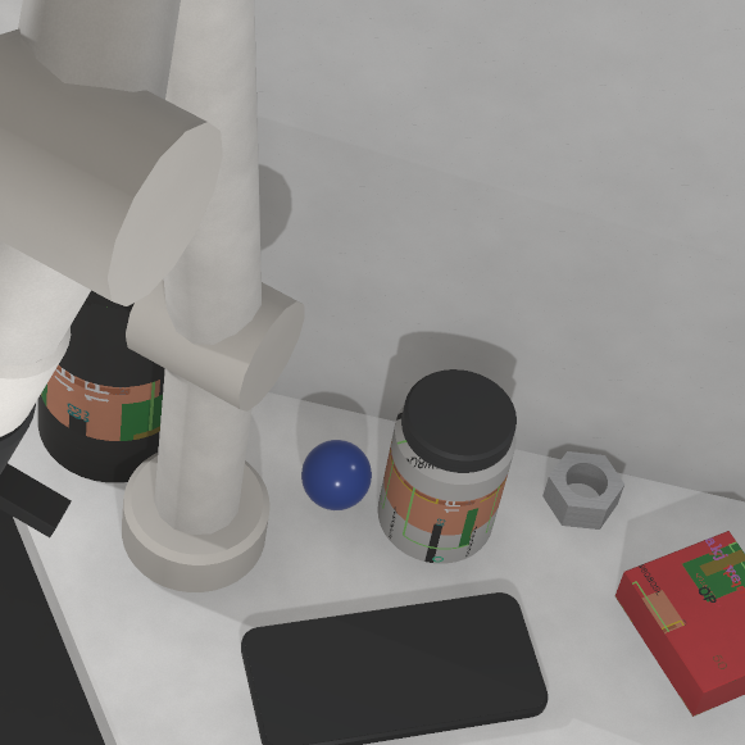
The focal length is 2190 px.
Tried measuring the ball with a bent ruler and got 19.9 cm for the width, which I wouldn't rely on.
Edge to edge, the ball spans 3.9 cm.
